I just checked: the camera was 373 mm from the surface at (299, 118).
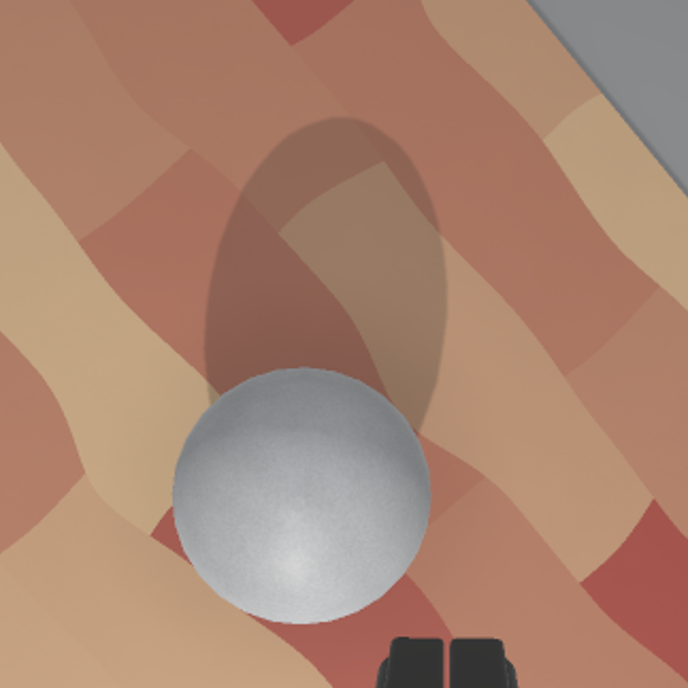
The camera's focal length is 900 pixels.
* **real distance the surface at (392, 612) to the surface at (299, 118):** 201 mm
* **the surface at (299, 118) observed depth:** 373 mm
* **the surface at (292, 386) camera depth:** 292 mm
